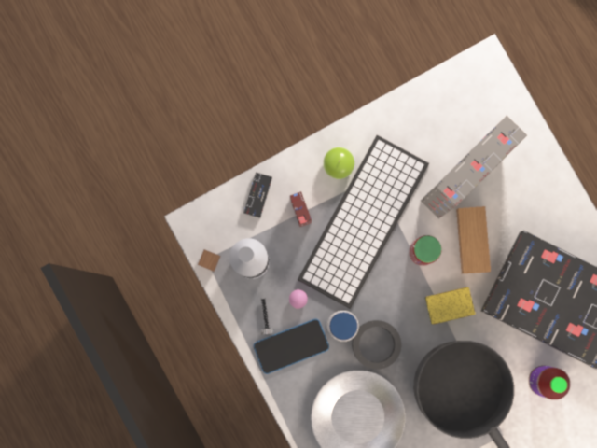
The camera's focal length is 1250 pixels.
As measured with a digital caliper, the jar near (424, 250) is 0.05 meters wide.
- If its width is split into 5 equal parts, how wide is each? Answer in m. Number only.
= 0.01
